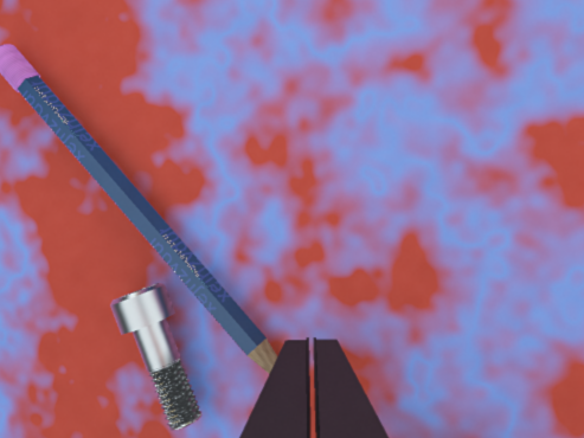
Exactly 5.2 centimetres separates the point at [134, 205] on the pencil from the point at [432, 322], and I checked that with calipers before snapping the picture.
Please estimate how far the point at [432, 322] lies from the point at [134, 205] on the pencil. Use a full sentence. In the real scene, the point at [134, 205] on the pencil and the point at [432, 322] are separated by 5.2 centimetres, point to point.
